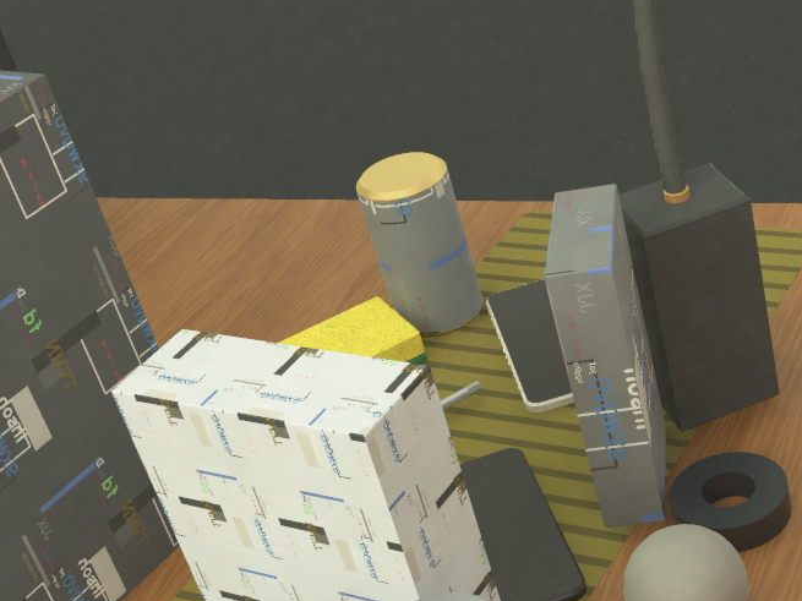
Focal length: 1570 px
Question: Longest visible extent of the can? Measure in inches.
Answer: It's 5.2 in long.

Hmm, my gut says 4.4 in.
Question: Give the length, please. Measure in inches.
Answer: About 5.2 in.

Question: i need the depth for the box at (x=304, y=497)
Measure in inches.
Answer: I'd say 30.3 in.

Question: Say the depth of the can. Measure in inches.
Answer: 43.7 in, roughly.

